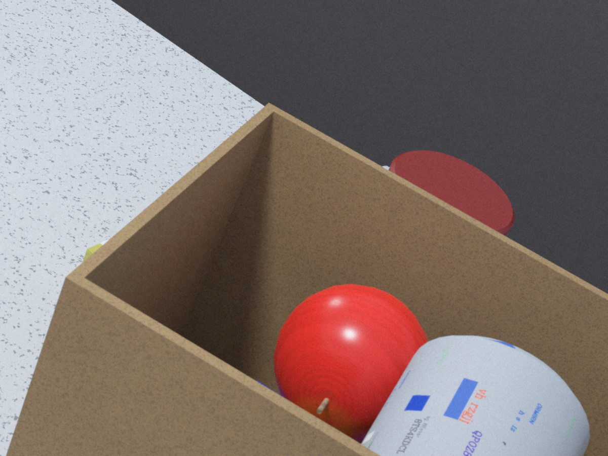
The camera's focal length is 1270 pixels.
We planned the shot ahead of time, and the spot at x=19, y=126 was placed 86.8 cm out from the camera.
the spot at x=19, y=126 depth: 86.8 cm
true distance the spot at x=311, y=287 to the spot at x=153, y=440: 19.8 cm
